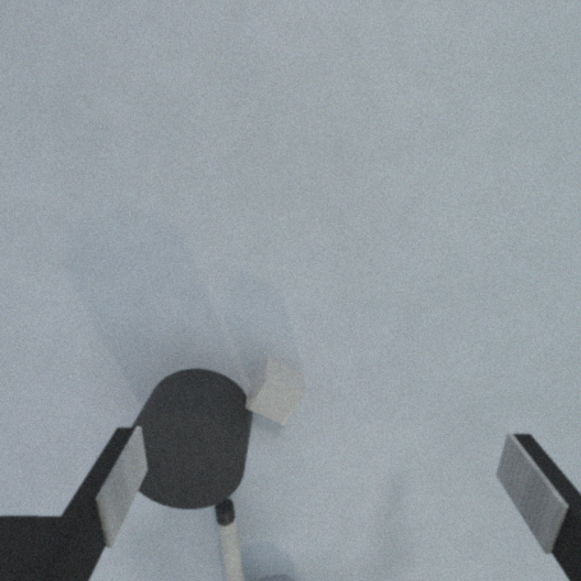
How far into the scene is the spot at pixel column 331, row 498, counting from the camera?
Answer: 19.8 cm.
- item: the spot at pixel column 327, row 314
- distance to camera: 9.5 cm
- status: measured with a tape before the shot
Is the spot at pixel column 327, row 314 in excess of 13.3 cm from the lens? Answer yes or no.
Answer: No.
